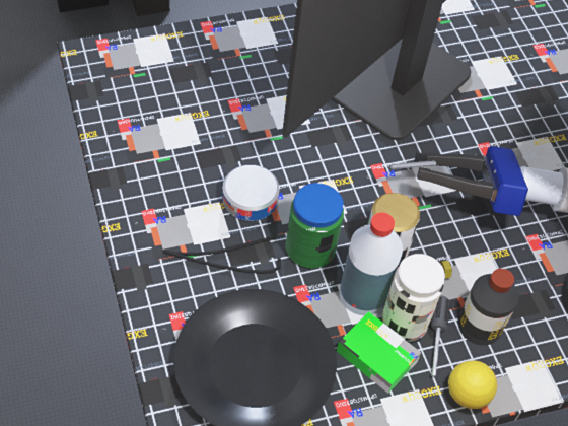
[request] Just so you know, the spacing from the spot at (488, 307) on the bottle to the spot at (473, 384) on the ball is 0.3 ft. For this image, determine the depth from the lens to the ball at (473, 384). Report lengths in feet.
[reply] 3.8 ft
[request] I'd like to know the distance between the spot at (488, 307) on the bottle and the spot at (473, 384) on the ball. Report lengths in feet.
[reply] 0.3 ft
